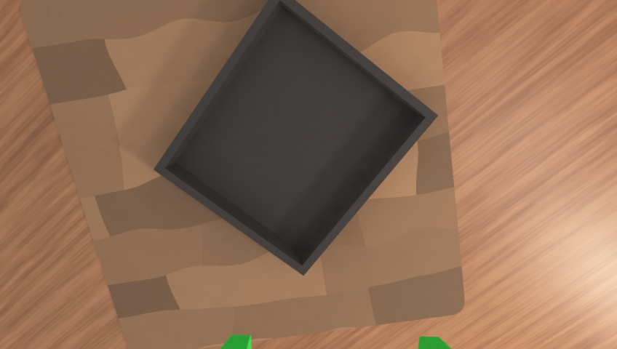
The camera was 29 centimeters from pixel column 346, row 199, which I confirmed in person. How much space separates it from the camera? 29 centimeters
